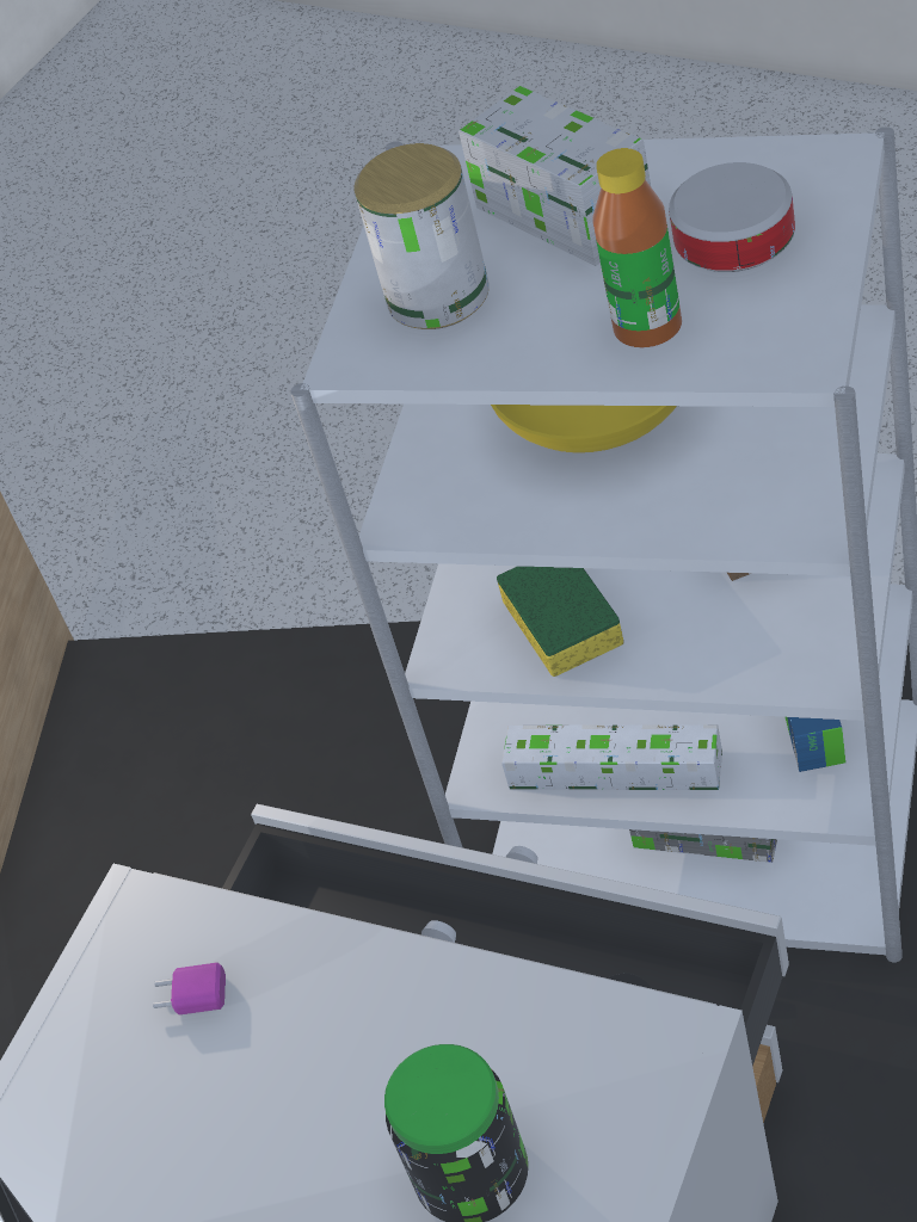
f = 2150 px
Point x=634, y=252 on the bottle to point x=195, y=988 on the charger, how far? Around 0.64 meters
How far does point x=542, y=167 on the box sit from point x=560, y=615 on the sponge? Around 0.38 meters
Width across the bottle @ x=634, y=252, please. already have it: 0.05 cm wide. Roughly 0.05 meters. The 0.05 cm figure must have the wrong number or unit.
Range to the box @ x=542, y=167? Around 1.49 meters
